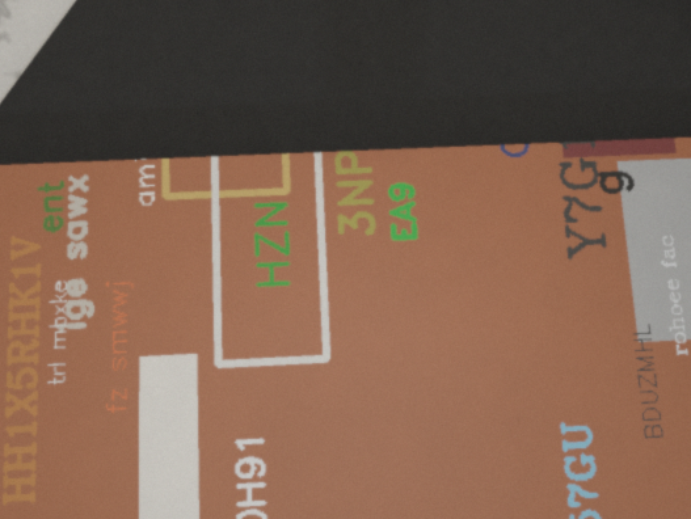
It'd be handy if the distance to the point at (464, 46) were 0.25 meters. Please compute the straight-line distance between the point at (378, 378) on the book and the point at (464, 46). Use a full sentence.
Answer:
A string stretched from the point at (378, 378) on the book to the point at (464, 46) would measure 0.09 meters.
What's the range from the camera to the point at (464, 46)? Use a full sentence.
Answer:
The z-distance from the camera to the point at (464, 46) is 0.2 meters.
